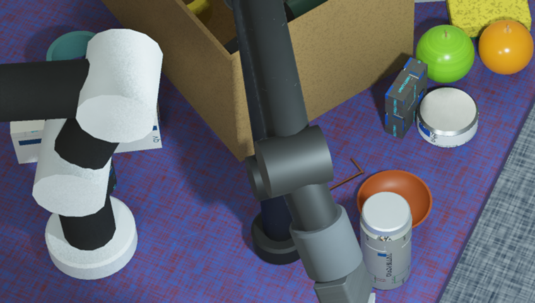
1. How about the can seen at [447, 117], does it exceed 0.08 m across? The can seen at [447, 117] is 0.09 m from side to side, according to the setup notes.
Yes.
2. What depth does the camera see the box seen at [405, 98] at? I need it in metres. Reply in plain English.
The z-distance from the camera to the box seen at [405, 98] is 2.48 m.
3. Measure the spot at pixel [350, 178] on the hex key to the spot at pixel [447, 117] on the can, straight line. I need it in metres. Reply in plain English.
Between the spot at pixel [350, 178] on the hex key and the spot at pixel [447, 117] on the can, the distance is 0.17 m.
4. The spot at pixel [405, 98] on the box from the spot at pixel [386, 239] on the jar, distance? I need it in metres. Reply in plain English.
The spot at pixel [405, 98] on the box and the spot at pixel [386, 239] on the jar are 0.28 m apart.
